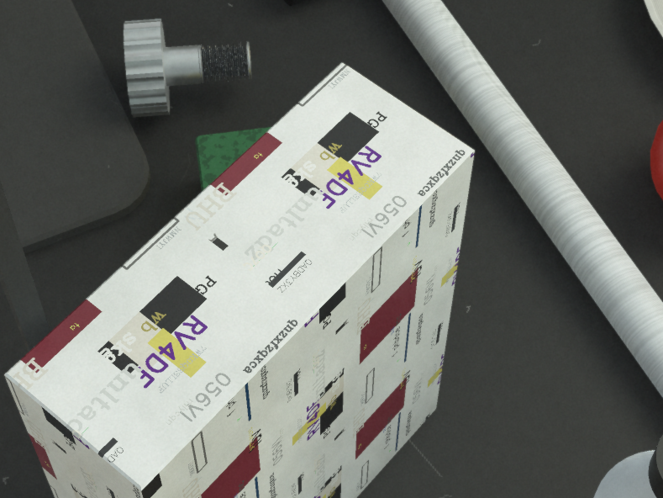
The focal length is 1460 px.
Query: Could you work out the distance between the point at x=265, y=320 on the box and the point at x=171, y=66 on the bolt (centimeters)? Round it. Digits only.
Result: 30
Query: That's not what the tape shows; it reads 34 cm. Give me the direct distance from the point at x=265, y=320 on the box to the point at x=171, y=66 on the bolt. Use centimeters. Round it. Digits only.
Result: 34
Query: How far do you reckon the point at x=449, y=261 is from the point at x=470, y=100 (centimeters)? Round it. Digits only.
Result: 23
